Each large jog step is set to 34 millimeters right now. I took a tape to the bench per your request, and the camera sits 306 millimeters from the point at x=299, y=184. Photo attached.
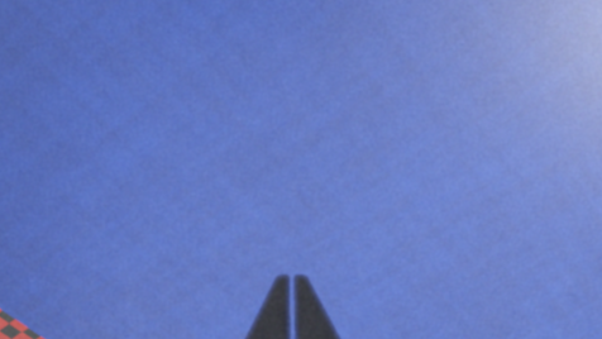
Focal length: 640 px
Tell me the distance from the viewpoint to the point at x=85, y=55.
263 millimeters from the camera.
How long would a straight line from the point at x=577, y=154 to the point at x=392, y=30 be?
114 millimeters
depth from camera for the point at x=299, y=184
The stated value is 306 millimeters.
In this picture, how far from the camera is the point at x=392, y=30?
Depth: 266 millimeters.
